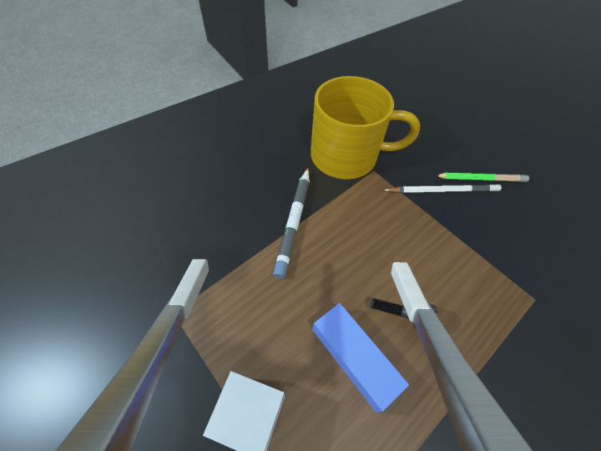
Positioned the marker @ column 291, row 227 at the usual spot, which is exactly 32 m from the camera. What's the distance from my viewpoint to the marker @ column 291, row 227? It looks closer to 32.1 centimeters, so I'd double-check that 32 m.
